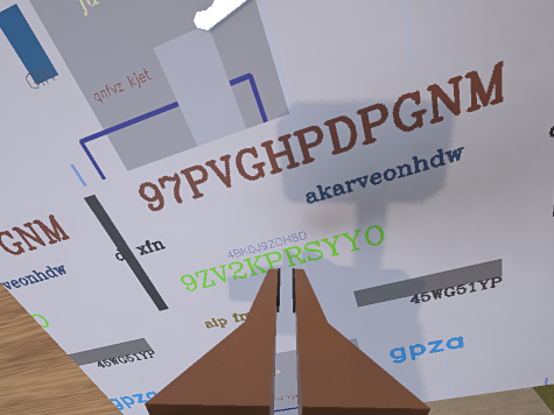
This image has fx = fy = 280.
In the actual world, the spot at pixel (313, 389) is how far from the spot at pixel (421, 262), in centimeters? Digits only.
11.7
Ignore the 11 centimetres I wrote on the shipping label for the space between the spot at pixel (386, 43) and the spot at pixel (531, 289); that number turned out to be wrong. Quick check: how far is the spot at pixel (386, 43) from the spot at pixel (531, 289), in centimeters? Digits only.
16.1
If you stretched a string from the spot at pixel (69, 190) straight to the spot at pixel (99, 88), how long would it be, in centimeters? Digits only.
5.9
